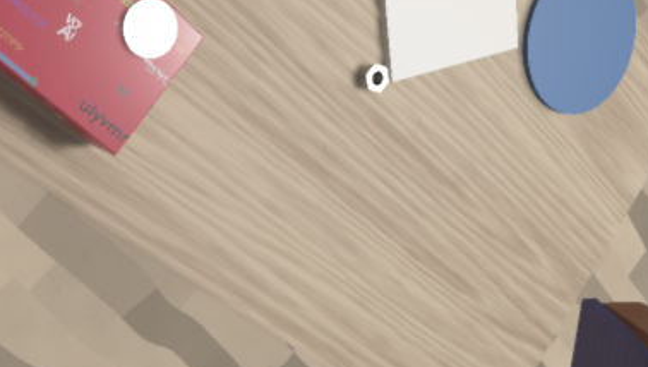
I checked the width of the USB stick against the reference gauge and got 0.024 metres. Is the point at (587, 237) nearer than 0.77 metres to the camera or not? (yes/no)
Yes.
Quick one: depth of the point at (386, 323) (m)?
Its depth is about 0.49 metres.
